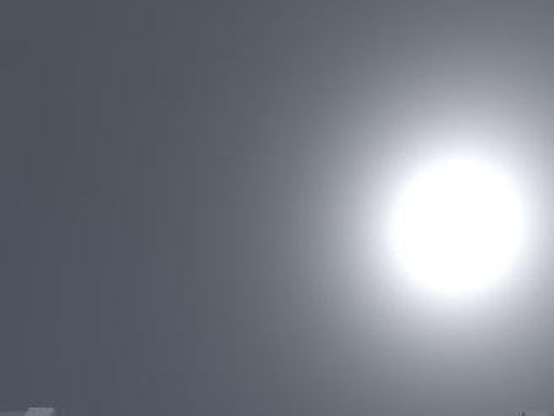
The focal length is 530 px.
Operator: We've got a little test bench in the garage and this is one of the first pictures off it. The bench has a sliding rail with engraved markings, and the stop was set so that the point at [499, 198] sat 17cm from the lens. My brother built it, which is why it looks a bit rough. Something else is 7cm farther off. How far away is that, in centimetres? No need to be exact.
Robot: That comes to 24cm.
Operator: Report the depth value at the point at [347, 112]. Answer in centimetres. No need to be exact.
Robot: The camera is separated from the point at [347, 112] by 19cm.
